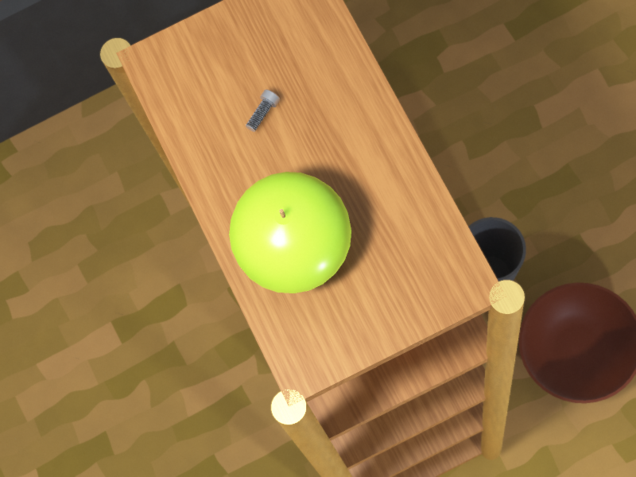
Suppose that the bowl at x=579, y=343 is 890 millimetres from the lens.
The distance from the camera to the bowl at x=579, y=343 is 890 millimetres.
